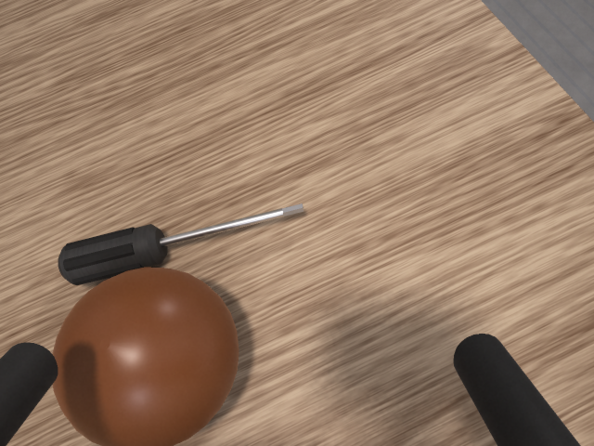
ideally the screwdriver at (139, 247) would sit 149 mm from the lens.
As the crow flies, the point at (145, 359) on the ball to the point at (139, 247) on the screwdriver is 76 mm.
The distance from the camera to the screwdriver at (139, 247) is 198 mm.
